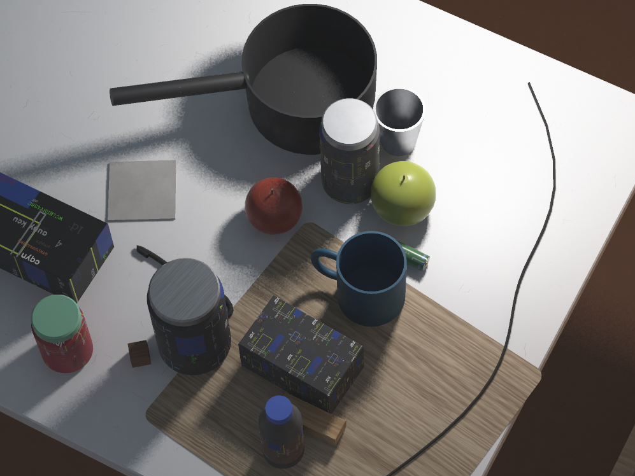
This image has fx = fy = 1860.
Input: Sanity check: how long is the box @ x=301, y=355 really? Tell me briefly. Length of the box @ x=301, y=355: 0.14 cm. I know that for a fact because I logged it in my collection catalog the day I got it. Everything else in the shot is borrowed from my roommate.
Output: It looks closer to 0.14 metres, so I'd double-check that 0.14 cm.
